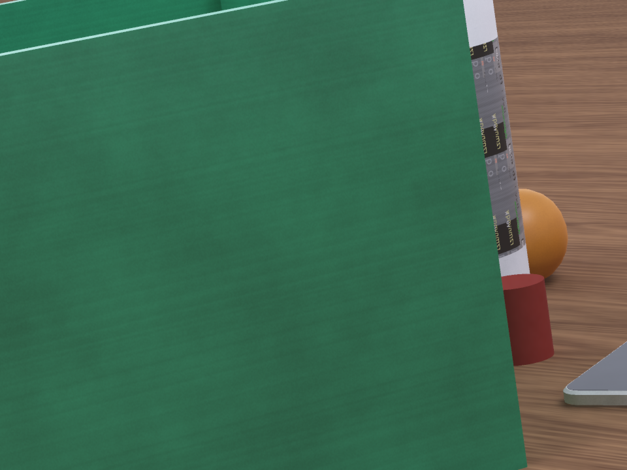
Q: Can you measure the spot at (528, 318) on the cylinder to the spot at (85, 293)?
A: Looks like 12.9 inches.
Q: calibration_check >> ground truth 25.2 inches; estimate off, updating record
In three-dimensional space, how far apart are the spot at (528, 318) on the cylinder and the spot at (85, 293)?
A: 25.2 inches
